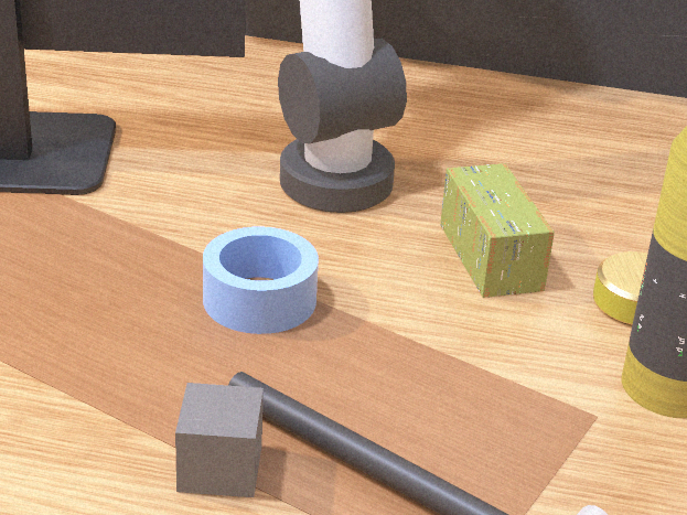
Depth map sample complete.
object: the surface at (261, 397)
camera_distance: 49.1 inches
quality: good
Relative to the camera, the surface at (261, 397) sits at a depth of 49.1 inches.
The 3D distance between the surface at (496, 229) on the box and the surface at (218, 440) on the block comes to 18.2 inches.
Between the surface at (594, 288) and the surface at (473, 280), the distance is 5.6 inches.
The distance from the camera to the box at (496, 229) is 59.2 inches.
